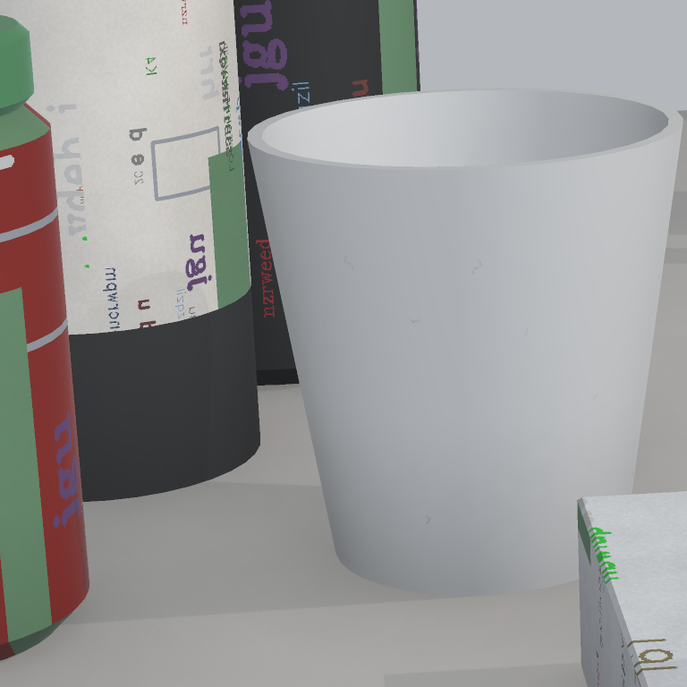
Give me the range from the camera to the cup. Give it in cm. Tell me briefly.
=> About 45.5 cm from the camera.
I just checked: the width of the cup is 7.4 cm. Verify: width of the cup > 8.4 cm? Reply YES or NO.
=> NO
